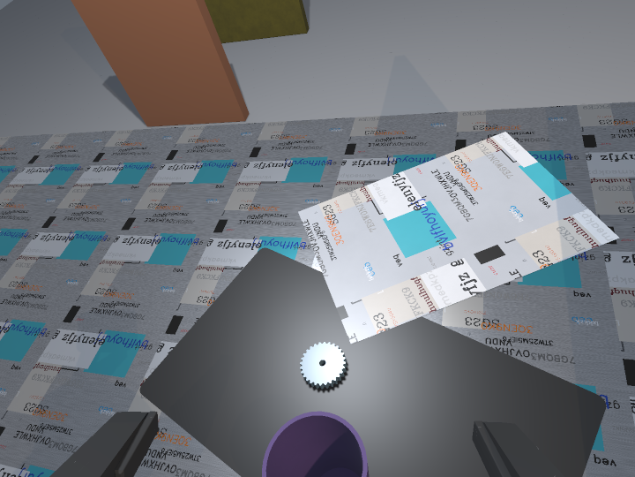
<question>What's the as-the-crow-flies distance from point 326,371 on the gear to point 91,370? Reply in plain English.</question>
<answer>Taking depth into account, point 326,371 on the gear and point 91,370 are 0.275 m apart.</answer>
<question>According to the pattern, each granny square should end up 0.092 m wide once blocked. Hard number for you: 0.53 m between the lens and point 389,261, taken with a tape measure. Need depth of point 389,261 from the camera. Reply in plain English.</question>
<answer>Point 389,261 sits 0.53 m from the camera.</answer>
